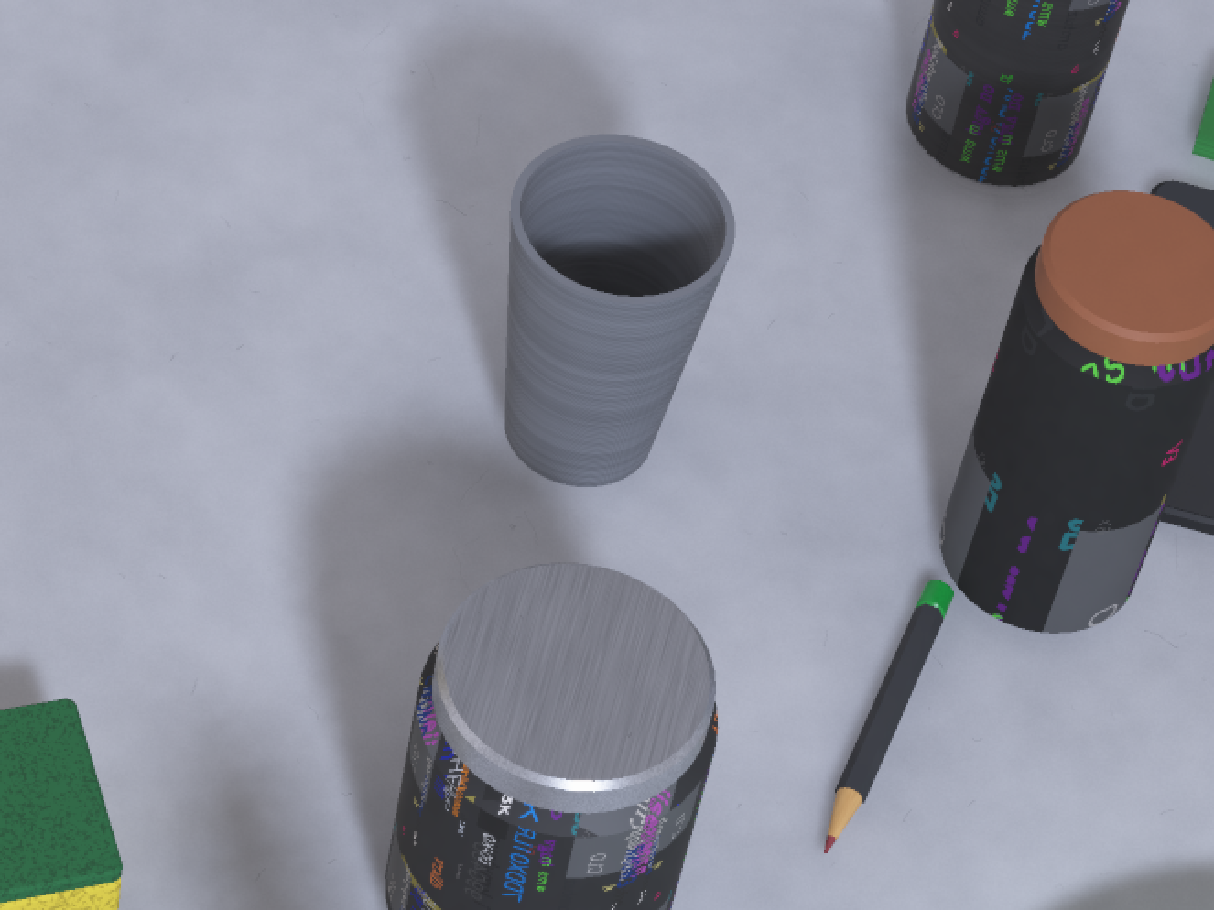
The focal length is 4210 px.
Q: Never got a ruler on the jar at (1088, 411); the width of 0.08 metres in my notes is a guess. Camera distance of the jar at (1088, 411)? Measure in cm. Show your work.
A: Actual size ≈ 6.5 cm
Endpoints: (992, 375), (1185, 448)
Apparent size = √((1185 - 992)² + (448 - 375)²) = 206 px
Distance = focal length · actual size / apparent size = 4210 · 6.5 / 206 = 132.8 cm
